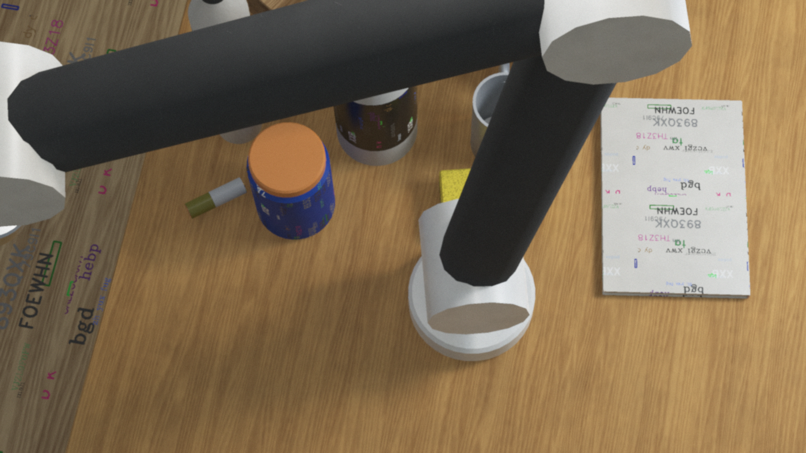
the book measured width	15 centimeters
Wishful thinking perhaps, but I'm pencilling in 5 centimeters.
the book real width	15 centimeters
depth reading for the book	179 centimeters
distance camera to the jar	168 centimeters
